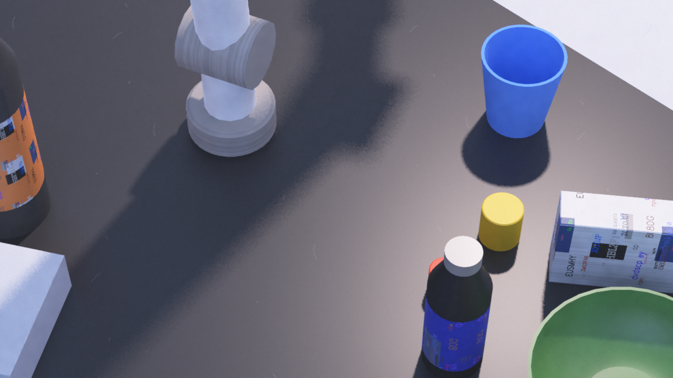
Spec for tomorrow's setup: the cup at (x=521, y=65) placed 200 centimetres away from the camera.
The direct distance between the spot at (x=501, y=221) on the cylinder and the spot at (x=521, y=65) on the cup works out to 19.4 centimetres.
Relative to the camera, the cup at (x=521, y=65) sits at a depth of 141 centimetres.
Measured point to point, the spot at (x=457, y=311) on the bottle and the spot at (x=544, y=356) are 10.9 centimetres apart.
